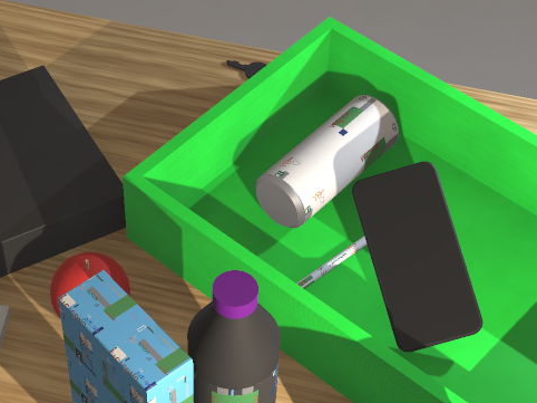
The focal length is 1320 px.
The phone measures 6.8cm across.
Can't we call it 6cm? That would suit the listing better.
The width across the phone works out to 6.8cm.
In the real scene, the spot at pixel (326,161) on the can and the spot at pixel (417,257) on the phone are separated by 11.8cm, point to point.
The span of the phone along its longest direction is 14cm.
